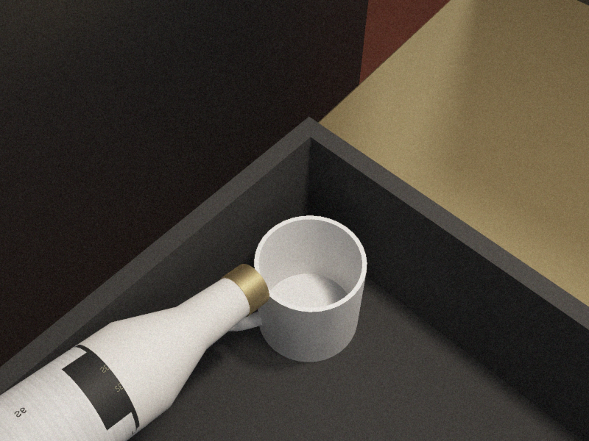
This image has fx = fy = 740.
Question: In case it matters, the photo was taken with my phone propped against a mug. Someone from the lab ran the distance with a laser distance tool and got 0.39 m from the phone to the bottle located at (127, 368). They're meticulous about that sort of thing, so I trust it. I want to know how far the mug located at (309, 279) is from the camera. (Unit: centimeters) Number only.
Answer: 56.7

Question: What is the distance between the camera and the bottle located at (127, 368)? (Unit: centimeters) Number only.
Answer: 39

